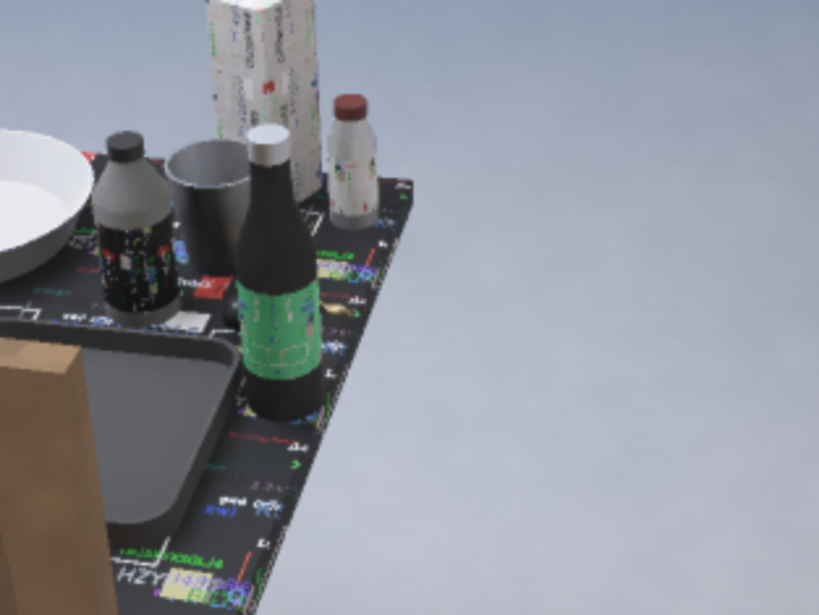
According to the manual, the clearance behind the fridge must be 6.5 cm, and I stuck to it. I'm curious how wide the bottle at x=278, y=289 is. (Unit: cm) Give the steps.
Distance ≈ 117.5 cm
Edges: (236, 275), (315, 271)
Size in the image = √((315 - 236)² + (275 - 271)²) = 79 px
Focal length ≈ 1620 px
Actual size = distance · size in the image / focal length = 117.5 · 79 / 1620 = 5.7 cm
